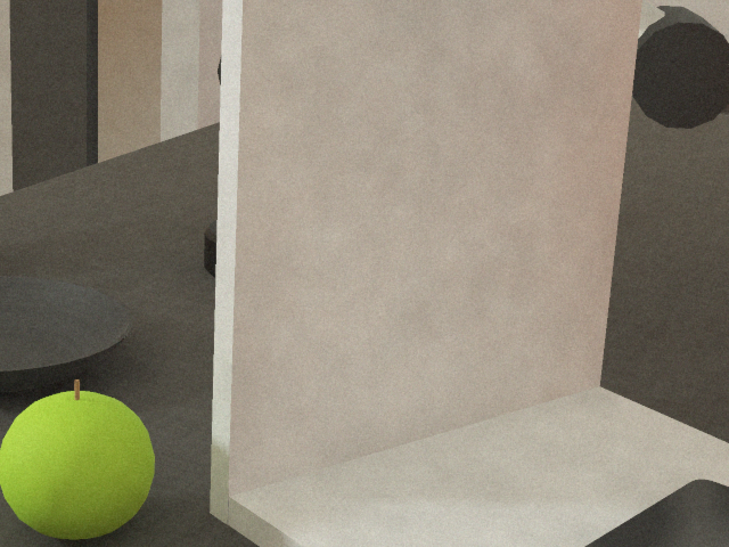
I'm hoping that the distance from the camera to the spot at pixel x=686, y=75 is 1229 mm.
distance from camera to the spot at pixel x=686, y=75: 1036 mm
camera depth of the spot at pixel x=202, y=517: 807 mm
